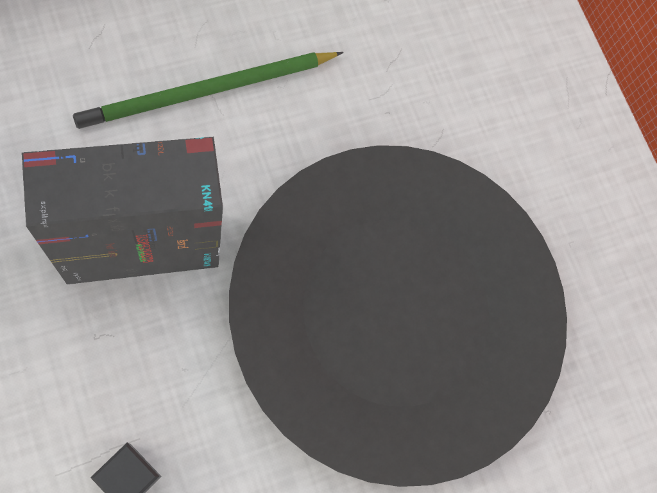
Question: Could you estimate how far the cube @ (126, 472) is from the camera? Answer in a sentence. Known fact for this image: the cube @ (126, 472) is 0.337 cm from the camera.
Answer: I think there's been a mix-up: it looks like 0.337 m, not 0.337 cm.

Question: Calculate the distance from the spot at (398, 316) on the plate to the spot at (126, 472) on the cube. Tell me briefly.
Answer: Just about 0.148 m.

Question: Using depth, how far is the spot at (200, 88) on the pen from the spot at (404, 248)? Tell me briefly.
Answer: Just about 0.135 m.

